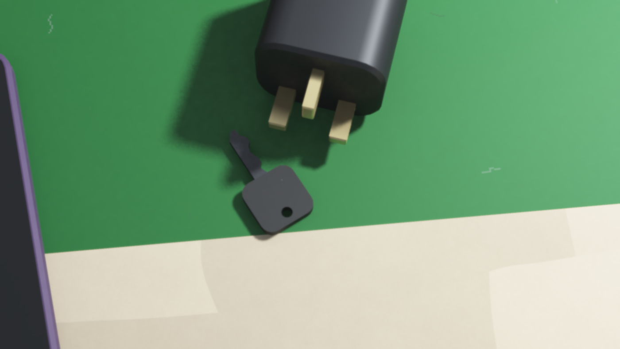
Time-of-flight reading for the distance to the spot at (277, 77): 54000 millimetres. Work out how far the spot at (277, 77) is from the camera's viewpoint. That 54000 millimetres doesn't fit this picture. I'd estimate 327 millimetres.
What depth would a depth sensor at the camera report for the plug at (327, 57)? approx. 306 millimetres
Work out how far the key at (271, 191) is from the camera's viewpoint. approx. 326 millimetres
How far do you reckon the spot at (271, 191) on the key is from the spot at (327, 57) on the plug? approx. 52 millimetres
